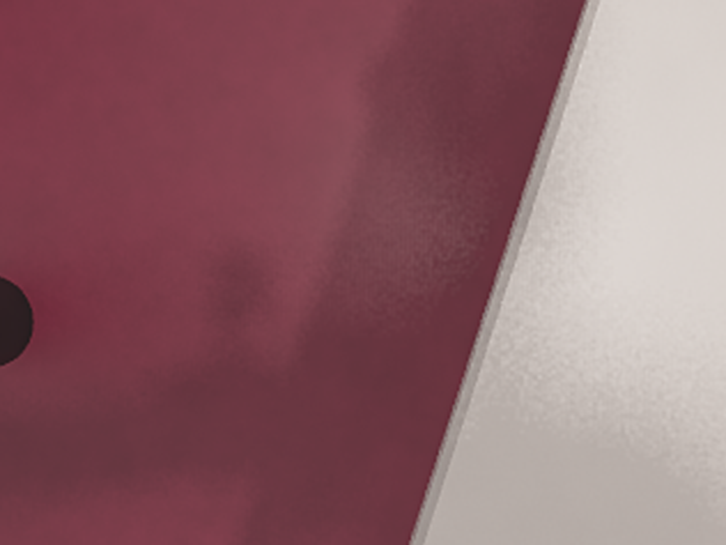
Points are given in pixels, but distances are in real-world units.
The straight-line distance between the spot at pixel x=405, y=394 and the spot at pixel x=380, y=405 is 2.7 centimetres.
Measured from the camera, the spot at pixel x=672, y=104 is 20.2 centimetres away.
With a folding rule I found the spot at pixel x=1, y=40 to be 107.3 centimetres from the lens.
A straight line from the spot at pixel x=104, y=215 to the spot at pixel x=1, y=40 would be 18.9 centimetres long.
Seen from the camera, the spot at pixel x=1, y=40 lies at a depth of 107.3 centimetres.
